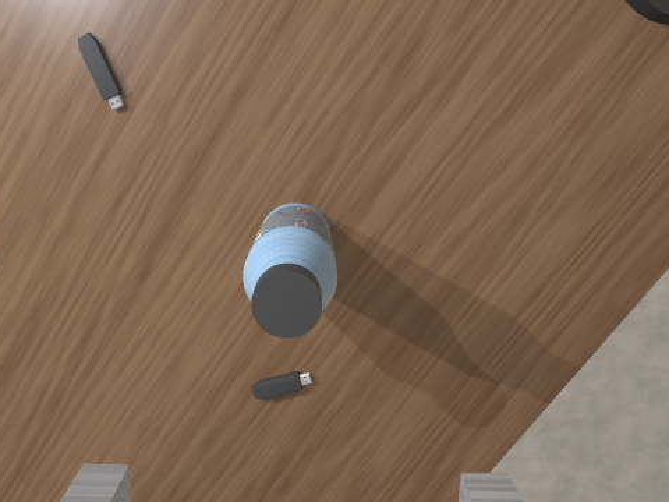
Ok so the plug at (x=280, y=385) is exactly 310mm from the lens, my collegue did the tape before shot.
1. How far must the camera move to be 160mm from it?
150mm
